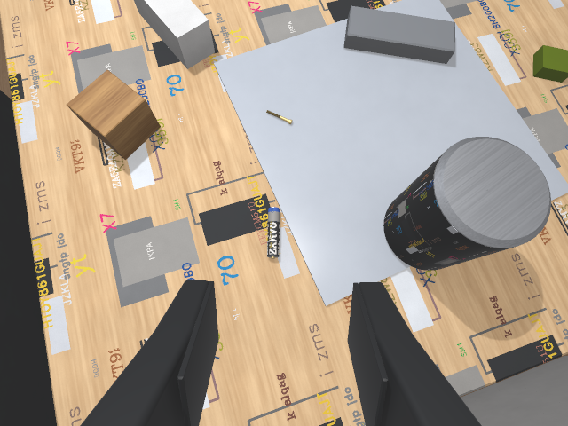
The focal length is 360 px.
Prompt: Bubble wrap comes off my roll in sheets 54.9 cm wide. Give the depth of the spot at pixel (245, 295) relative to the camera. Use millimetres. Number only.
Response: 305

